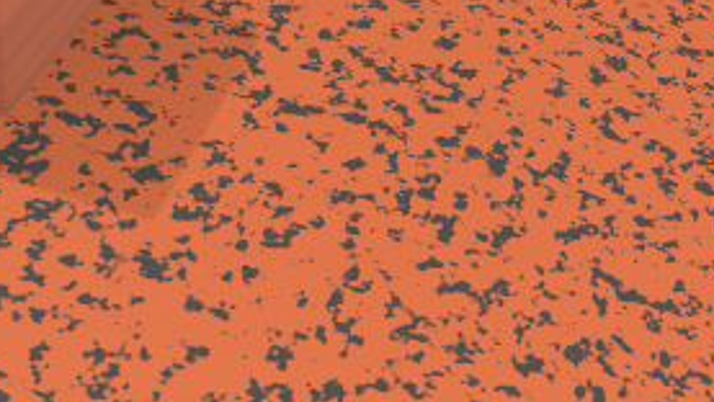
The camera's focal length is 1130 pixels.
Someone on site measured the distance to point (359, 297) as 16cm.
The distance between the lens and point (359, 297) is 16cm.
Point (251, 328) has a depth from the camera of 15cm.
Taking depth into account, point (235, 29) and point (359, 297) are 6cm apart.
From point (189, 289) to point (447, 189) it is 4cm.
